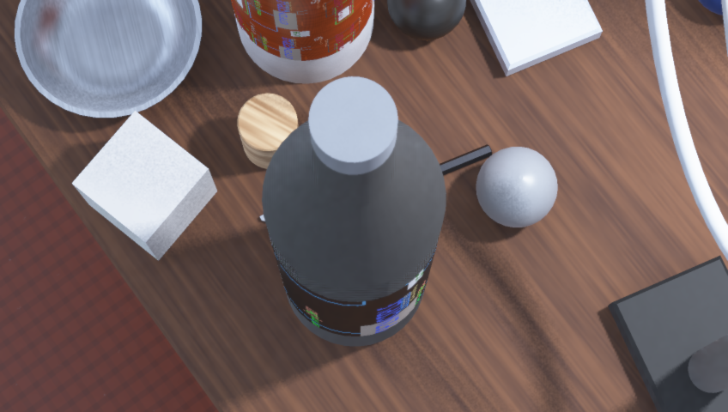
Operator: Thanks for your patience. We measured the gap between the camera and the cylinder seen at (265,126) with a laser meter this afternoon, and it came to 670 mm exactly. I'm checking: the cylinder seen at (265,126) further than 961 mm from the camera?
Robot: nope
